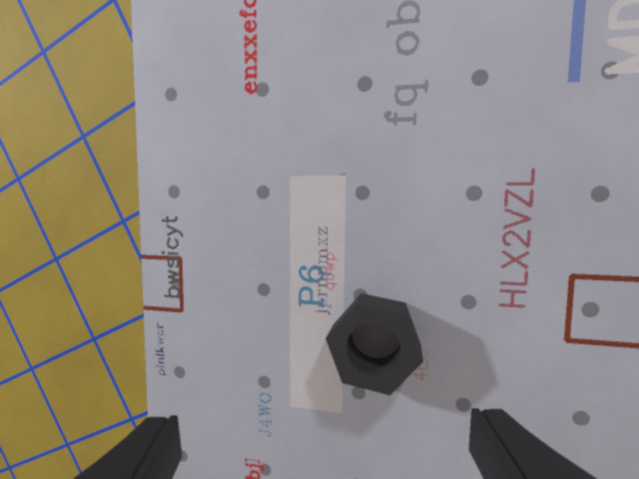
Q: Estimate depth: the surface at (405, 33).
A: About 174 millimetres.
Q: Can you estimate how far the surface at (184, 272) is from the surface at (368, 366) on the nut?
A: ~111 millimetres
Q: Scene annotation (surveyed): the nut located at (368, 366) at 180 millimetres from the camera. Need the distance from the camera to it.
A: The stated value is 180 millimetres.
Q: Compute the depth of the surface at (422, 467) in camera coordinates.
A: Depth: 192 millimetres.
